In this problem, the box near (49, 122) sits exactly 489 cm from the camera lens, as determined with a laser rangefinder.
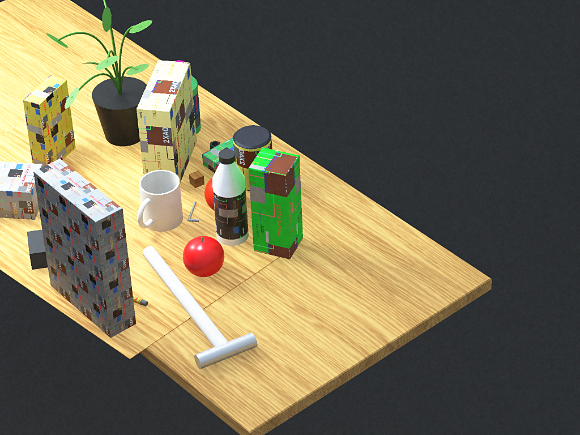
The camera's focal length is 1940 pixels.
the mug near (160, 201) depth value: 470 cm
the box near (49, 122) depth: 489 cm
